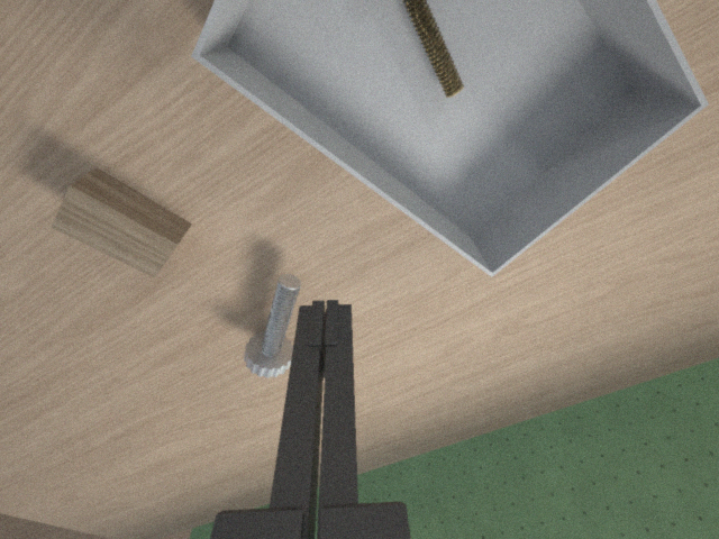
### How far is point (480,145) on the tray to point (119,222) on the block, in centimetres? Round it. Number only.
21

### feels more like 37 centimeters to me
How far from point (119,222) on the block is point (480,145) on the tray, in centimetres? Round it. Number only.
21

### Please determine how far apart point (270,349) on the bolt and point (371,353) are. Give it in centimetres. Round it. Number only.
10

